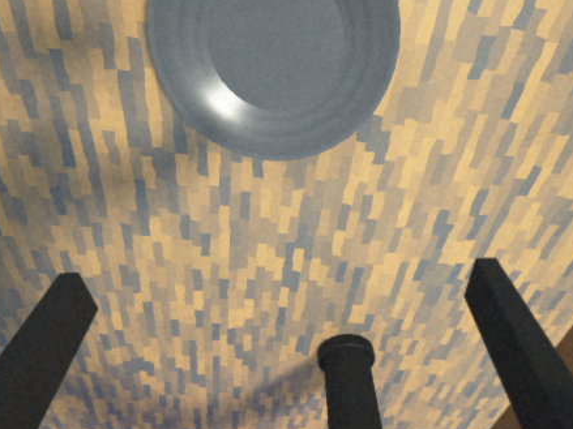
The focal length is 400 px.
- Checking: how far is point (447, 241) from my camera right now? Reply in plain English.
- The depth is 49.5 cm.
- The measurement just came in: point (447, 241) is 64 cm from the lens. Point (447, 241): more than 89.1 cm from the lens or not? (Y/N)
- N
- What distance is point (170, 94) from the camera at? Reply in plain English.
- The depth is 47.9 cm.
